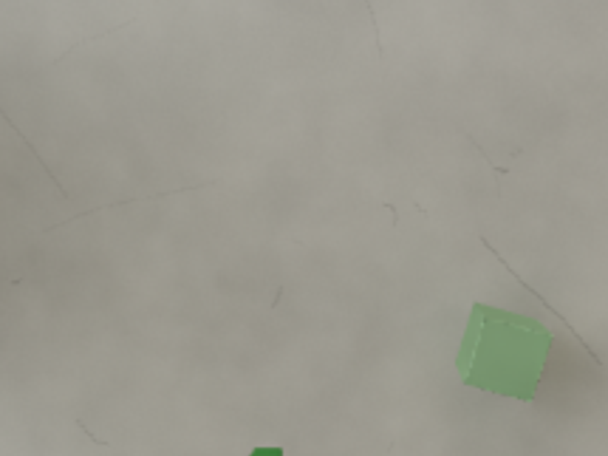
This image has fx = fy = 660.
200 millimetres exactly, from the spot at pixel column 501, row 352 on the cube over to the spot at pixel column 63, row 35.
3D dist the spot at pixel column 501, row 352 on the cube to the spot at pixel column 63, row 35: 200 millimetres
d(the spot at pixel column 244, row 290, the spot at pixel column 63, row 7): 124 millimetres
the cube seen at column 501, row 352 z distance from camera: 232 millimetres
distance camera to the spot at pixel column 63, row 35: 264 millimetres
